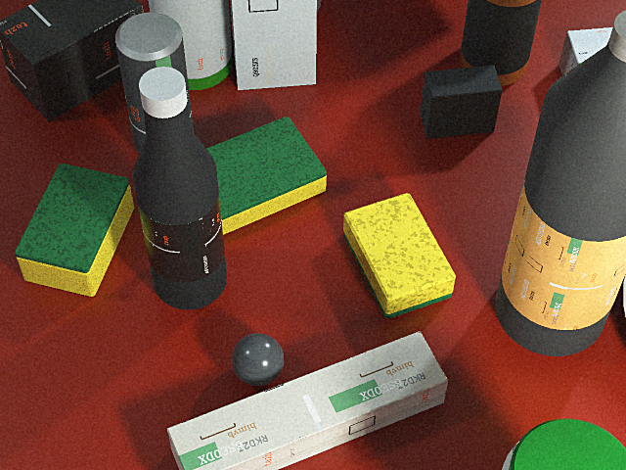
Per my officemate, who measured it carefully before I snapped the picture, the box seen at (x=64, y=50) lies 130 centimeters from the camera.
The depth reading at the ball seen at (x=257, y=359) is 112.7 centimeters.
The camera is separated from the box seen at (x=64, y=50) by 130 centimeters.
